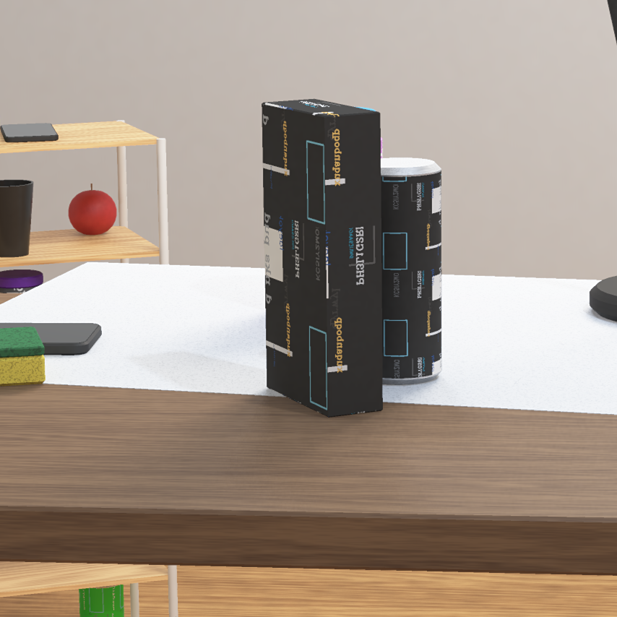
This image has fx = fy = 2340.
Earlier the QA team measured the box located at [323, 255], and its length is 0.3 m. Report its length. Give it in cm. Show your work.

Physical size ≈ 30.0 cm (from the question)
Answer: 30.0 cm
